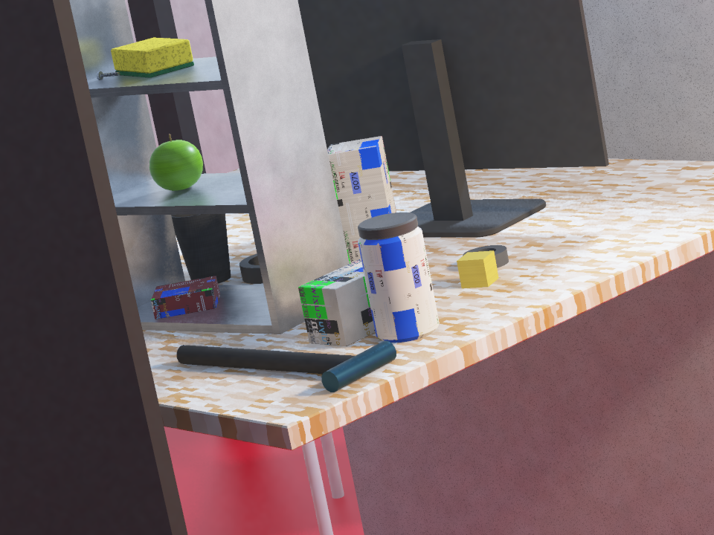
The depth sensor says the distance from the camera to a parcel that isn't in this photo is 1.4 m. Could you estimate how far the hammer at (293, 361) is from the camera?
around 2.68 m
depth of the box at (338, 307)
around 2.75 m
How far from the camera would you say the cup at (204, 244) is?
around 3.19 m
